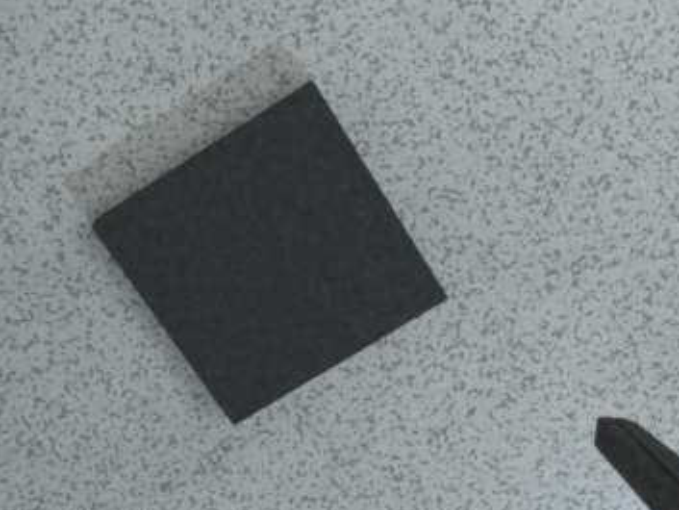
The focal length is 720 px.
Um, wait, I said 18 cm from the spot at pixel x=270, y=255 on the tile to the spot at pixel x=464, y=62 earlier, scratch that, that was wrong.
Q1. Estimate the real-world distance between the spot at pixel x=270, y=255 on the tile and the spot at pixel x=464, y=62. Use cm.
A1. around 6.4 cm

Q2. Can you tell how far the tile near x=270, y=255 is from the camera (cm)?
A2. around 17.1 cm

